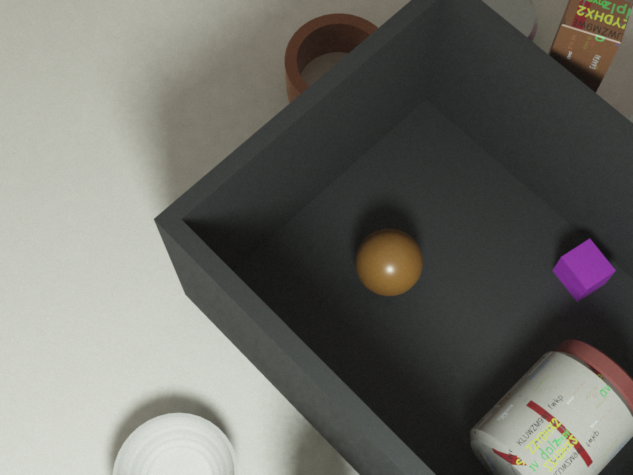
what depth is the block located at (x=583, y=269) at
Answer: 32.3 in
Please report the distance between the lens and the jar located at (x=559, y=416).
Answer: 28.4 in
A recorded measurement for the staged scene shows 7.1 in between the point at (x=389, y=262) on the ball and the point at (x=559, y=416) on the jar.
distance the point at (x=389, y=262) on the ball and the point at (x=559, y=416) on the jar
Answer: 7.1 in
